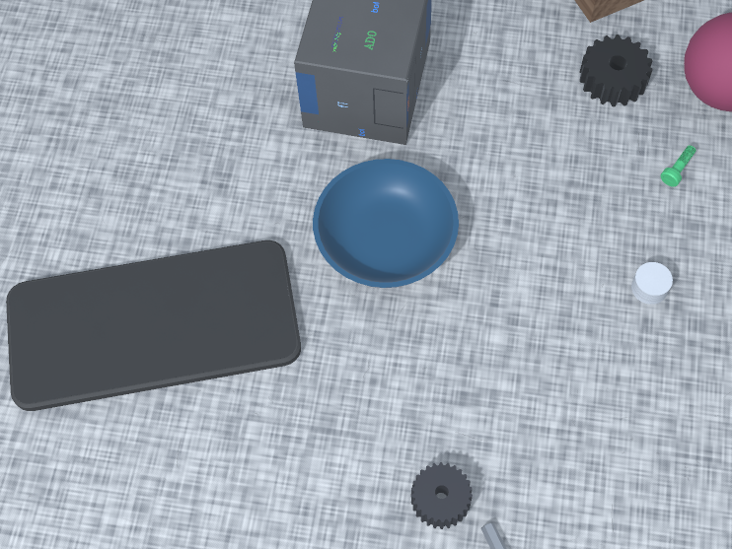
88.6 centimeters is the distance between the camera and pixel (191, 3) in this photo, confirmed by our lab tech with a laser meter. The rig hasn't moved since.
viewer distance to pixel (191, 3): 88.6 centimeters
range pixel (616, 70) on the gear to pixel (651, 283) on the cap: 16.9 centimeters
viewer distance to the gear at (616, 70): 82.6 centimeters
